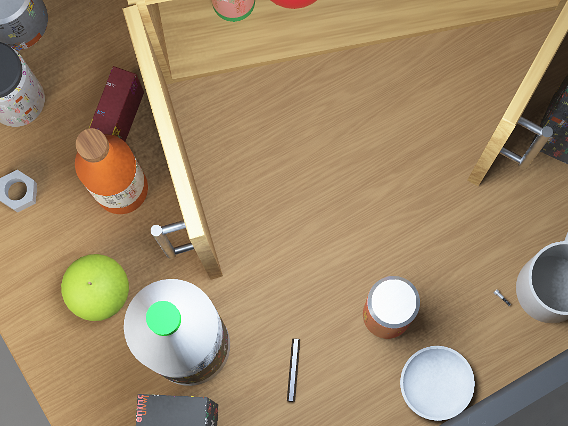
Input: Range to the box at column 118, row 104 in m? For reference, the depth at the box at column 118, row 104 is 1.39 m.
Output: 1.39
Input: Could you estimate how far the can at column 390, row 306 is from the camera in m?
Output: 1.31
